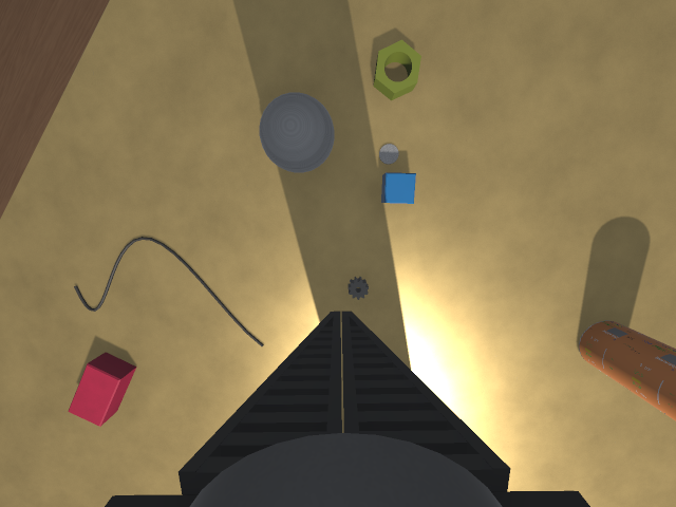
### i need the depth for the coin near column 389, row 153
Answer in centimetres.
29.6 cm

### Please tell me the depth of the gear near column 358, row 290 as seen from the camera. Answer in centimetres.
31.4 cm

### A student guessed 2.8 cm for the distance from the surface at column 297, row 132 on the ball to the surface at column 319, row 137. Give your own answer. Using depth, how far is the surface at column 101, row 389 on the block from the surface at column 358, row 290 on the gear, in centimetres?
30.2 cm

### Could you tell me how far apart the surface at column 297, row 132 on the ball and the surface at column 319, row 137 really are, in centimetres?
1.9 cm

